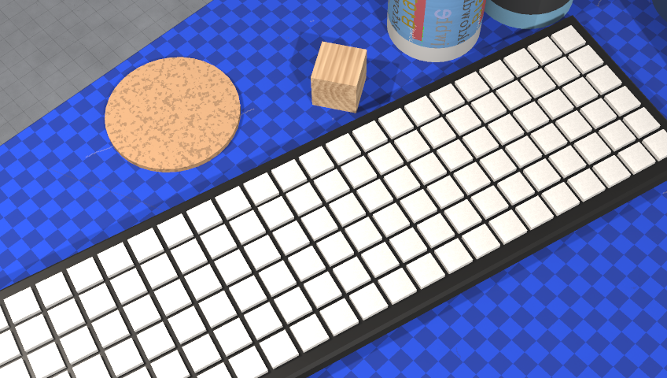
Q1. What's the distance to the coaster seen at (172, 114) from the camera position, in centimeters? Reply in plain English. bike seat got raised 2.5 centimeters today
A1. Relative to the camera, the coaster seen at (172, 114) sits at a depth of 61.1 centimeters.

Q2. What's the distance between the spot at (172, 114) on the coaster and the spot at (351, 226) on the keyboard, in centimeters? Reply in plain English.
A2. In the real scene, the spot at (172, 114) on the coaster and the spot at (351, 226) on the keyboard are separated by 14.6 centimeters, point to point.

